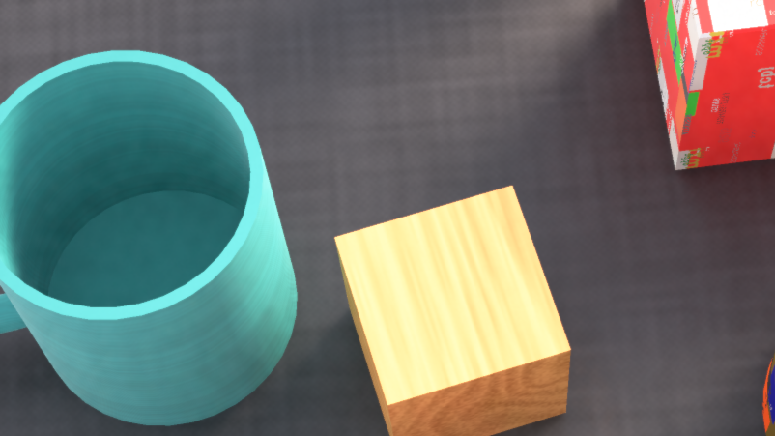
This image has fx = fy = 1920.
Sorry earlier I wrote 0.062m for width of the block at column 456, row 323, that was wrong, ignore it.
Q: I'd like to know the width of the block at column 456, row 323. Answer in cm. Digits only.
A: 4.8
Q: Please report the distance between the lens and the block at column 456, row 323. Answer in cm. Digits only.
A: 47.1
